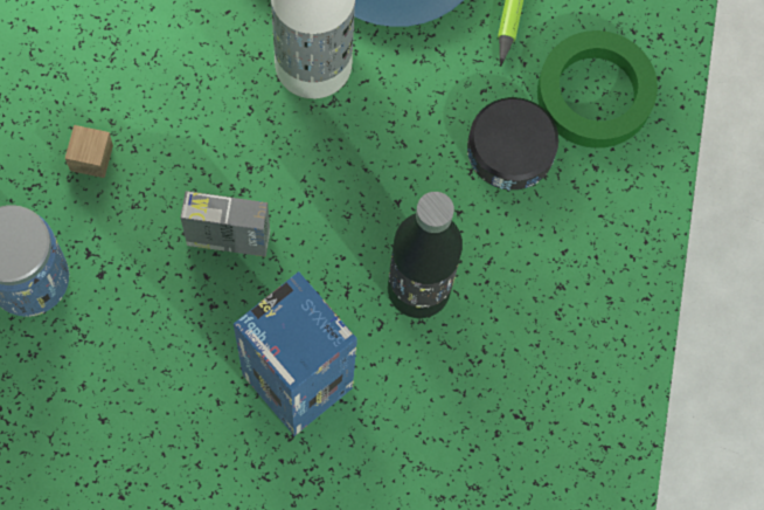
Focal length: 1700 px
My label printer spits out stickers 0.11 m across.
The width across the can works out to 0.08 m.
